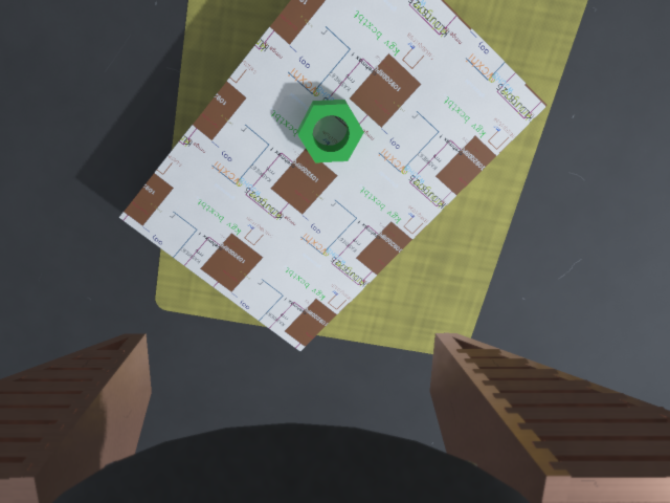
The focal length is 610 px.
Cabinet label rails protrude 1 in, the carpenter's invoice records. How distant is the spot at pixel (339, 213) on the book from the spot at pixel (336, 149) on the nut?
Around 1.8 in.
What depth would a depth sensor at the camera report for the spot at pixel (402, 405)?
18.7 in, roughly.
